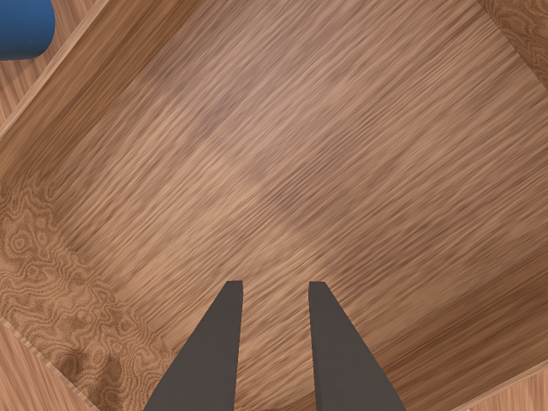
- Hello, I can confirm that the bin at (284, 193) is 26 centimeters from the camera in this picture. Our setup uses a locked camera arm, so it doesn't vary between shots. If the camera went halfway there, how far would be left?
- 13 centimeters.
